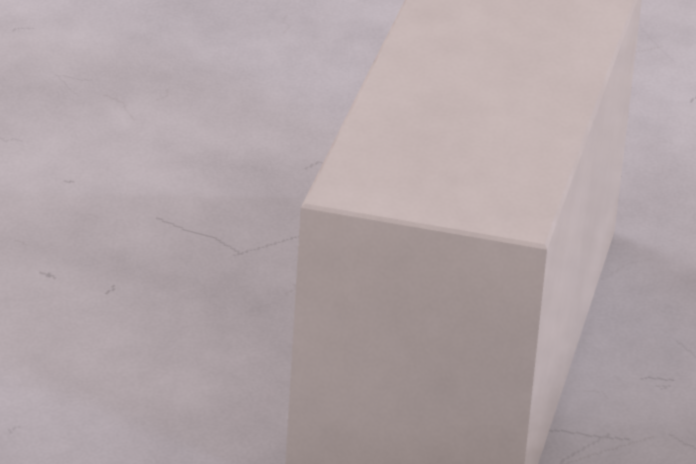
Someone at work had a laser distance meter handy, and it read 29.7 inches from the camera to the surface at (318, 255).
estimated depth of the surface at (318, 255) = 29.7 inches
